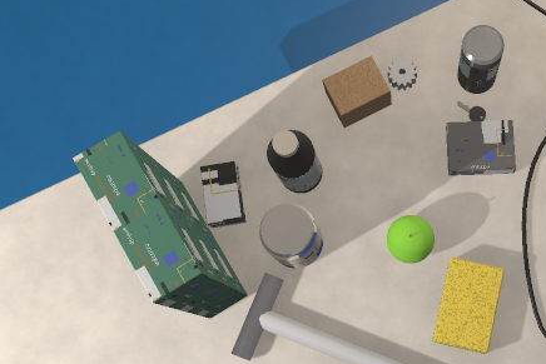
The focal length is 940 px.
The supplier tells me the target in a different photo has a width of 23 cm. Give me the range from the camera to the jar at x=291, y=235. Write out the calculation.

Physical size ≈ 6.6 cm
Edges: (272, 254), (310, 215)
Apparent size = √((310 − 272)² + (254 − 215)²) = 54 px
Depth = focal length × physical size ÷ apparent size = 940 × 6.6 ÷ 54 = 114.9 cm
